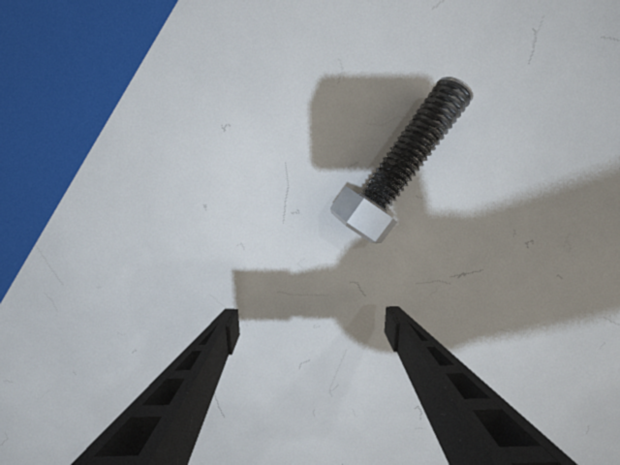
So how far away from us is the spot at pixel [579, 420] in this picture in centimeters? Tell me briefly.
The spot at pixel [579, 420] sits about 15.9 cm away.
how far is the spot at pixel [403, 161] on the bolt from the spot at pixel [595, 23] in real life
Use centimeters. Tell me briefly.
Estimated: 10.1 cm.
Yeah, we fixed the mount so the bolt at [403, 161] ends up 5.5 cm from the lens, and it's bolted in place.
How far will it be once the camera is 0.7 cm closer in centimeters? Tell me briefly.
Going by the figure you gave, it's 4.8 cm.
